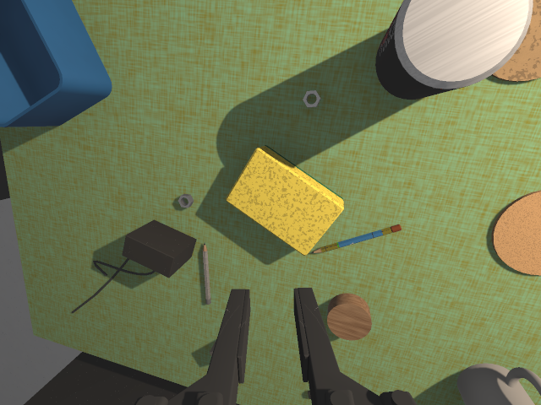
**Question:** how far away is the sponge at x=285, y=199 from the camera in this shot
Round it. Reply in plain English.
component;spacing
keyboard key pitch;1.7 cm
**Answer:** It's about 30 cm away.

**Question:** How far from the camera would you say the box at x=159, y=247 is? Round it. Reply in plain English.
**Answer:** Around 34 cm.

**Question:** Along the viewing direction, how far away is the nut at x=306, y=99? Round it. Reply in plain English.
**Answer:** It's roughly 29 cm from the lens.

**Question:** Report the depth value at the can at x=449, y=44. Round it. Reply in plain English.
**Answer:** About 17 cm.

